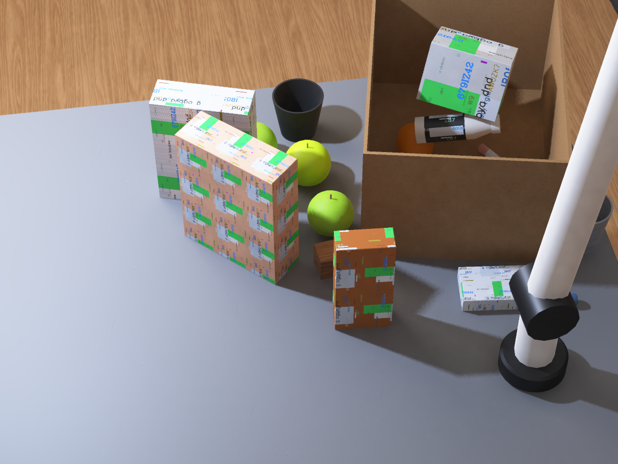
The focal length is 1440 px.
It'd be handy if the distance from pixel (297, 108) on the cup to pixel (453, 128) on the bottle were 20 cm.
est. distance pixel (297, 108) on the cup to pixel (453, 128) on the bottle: 30 cm
